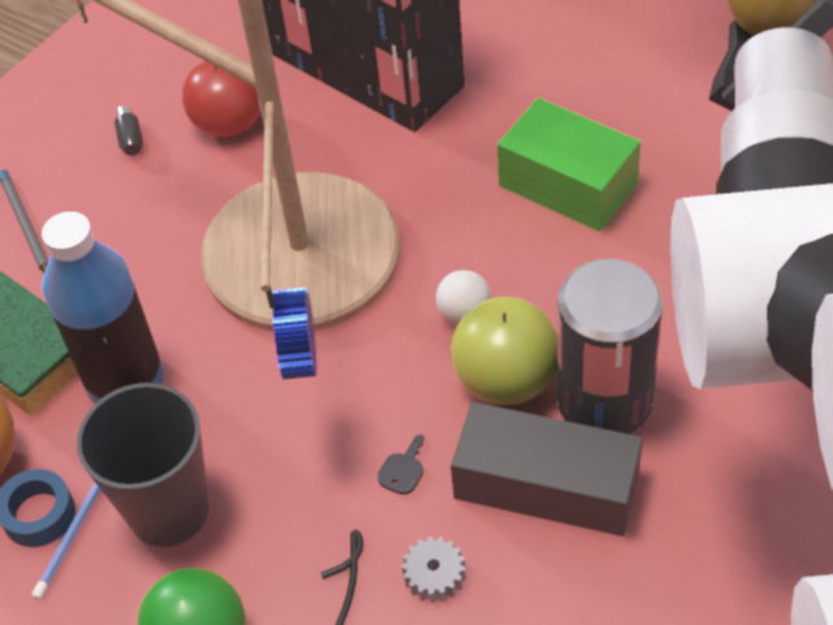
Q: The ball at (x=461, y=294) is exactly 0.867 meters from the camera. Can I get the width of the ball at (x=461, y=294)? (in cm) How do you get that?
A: Depth ~ 86.7 cm (your figure)
Edges: (438, 310), (482, 277)
Size in the image = sqrt((482 - 438)**2 + (310 - 277)**2) = 55 px
Focal length ~ 1500 px
True size = depth * size in the image / focal length = 86.7 * 55 / 1500 = 3.2 cm
